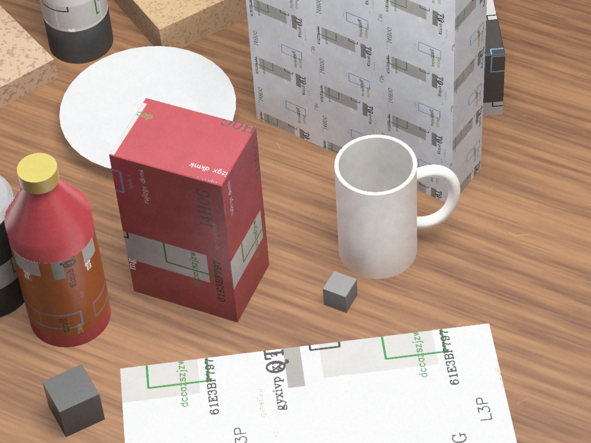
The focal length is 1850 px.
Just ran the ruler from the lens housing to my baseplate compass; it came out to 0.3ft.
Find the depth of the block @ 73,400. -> 4.6ft
